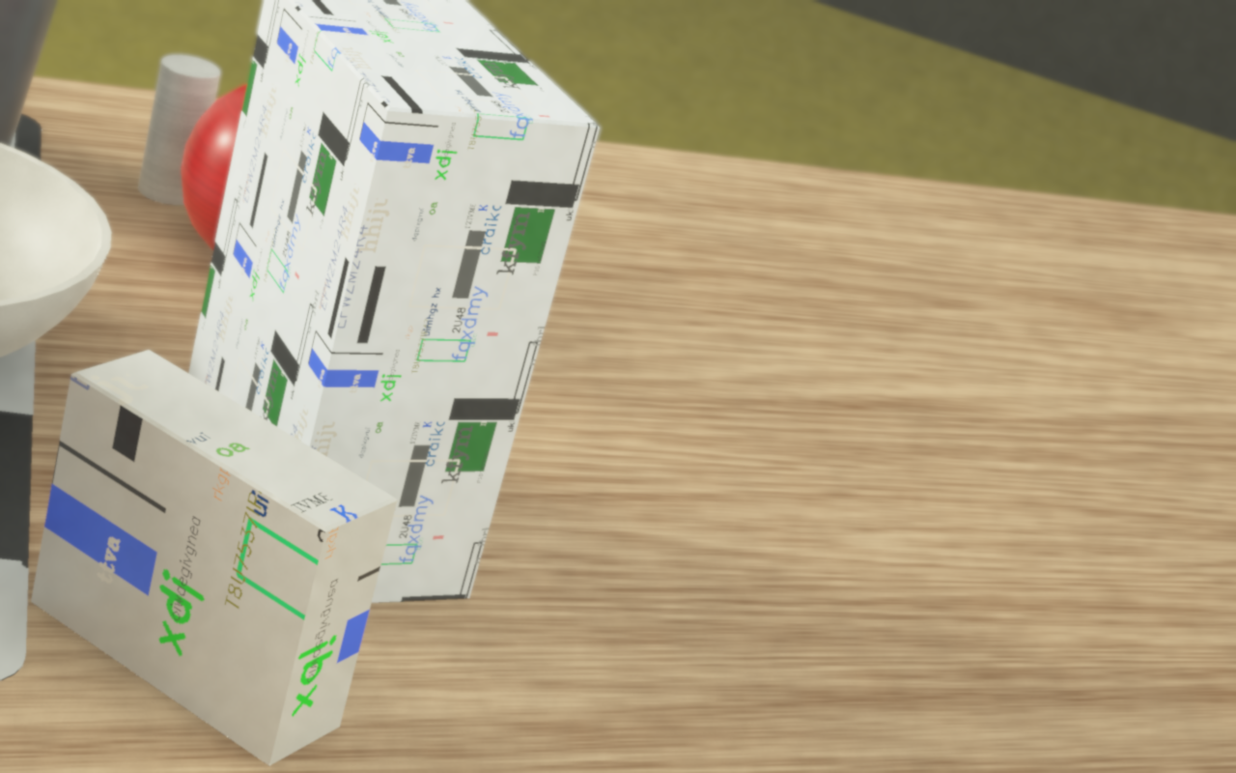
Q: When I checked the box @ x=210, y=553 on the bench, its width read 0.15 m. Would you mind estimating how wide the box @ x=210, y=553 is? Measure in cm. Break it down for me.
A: Physical size = 15.0 cm, as given
There's nothing to calculate: the width is 15.0 cm.
